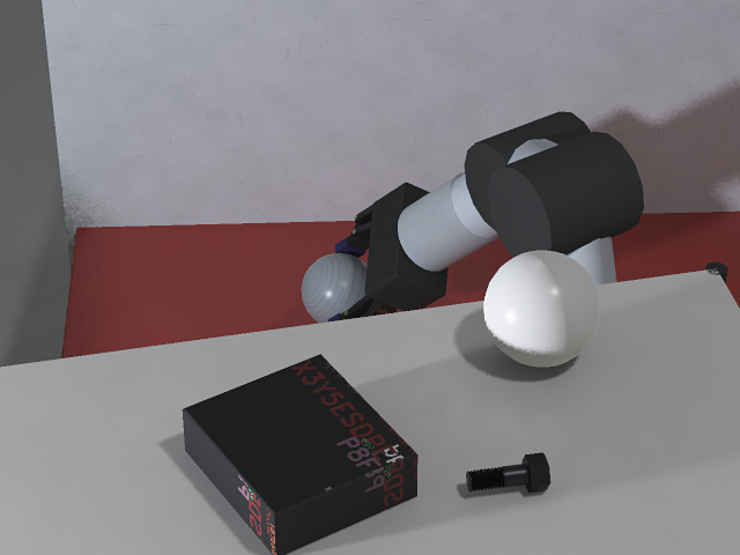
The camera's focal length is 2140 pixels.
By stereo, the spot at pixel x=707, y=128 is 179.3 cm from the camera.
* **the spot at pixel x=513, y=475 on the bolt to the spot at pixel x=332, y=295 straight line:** 74.8 cm
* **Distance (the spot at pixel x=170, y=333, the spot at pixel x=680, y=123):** 46 cm
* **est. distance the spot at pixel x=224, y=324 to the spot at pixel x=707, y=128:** 43.7 cm
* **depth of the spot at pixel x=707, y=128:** 179.3 cm
